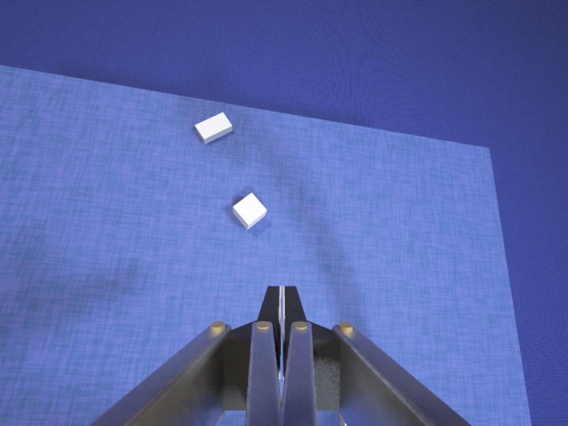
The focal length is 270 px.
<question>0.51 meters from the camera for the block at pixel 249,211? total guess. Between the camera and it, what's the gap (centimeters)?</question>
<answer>The block at pixel 249,211 sits about 42.6 cm away.</answer>
